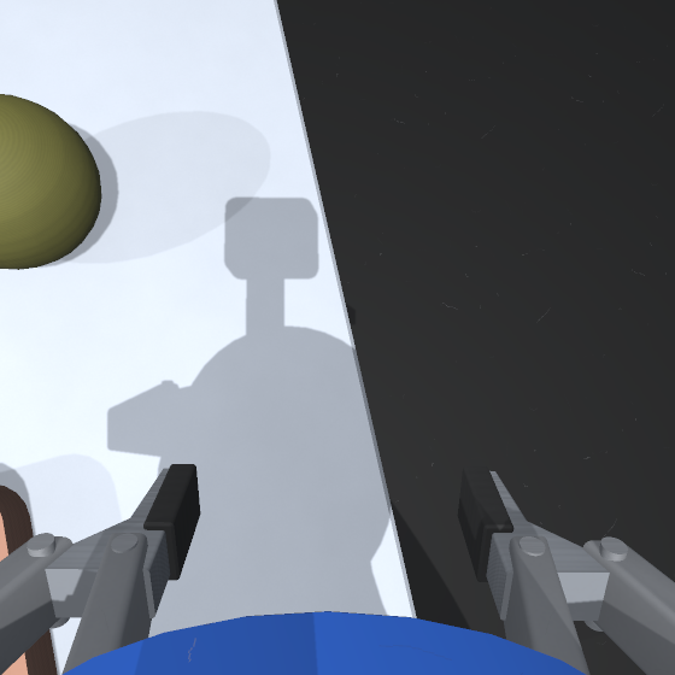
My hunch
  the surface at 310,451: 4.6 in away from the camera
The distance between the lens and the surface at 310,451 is 9.8 in.
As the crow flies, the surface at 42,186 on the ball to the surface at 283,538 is 6.5 in.
